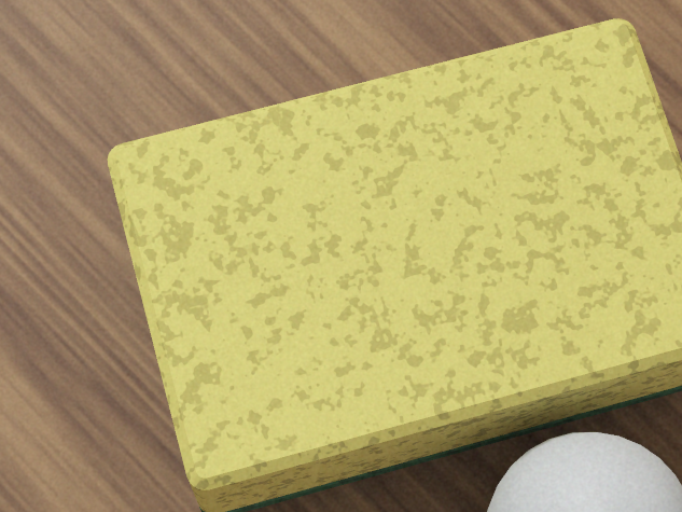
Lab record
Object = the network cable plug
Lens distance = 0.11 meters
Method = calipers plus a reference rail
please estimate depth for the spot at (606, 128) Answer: 0.382 meters.
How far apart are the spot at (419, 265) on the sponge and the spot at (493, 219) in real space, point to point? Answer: 0.018 meters.
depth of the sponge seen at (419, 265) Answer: 0.373 meters.
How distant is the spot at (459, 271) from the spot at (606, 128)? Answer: 0.044 meters.
